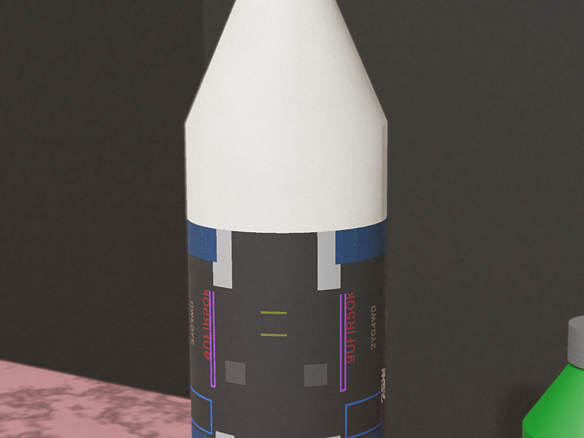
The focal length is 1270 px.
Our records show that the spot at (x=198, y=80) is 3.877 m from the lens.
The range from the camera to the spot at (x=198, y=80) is 3.877 m.
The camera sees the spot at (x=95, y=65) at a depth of 3.993 m.
